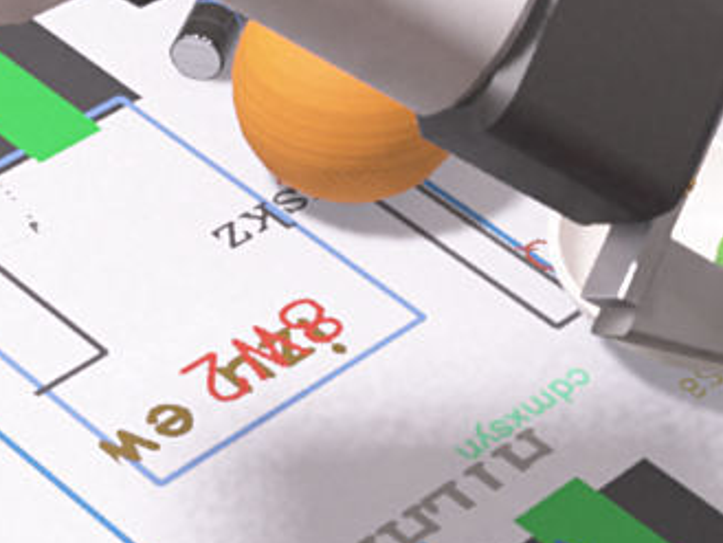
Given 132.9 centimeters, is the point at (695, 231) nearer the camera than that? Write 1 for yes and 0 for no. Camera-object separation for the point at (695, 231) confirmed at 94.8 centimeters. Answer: 1.
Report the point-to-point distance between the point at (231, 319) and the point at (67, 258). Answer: Straight line: 5.7 centimeters.
